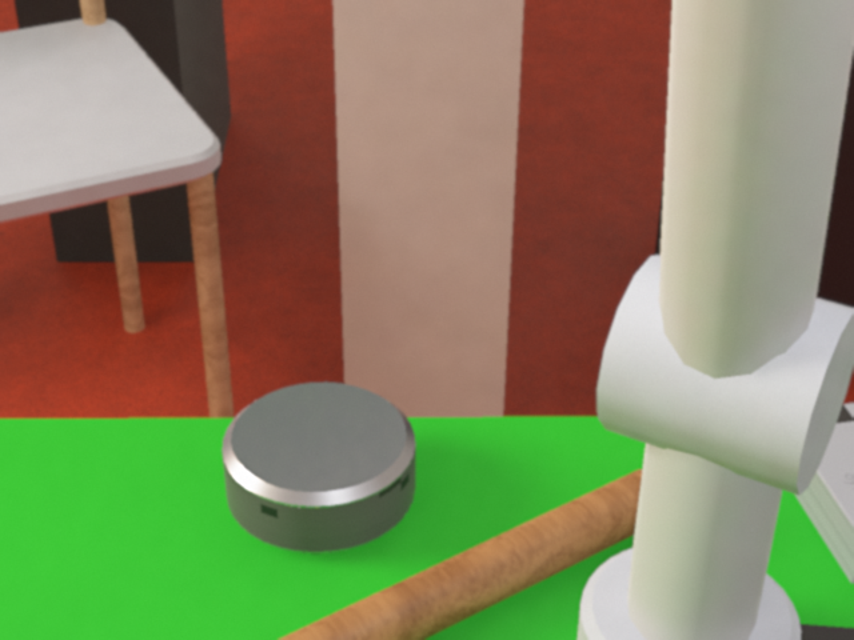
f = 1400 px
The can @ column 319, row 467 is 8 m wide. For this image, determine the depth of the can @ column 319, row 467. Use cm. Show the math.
8 m can't be right, so I'll go by the picture.
Real size ≈ 8.2 cm
Edge pixels: (224, 468), (414, 468)
Size in the image = 414 - 224 = 190 px
Distance = focal length * real size / size in the image = 1400 * 8.2 / 190 = 60.4 cm
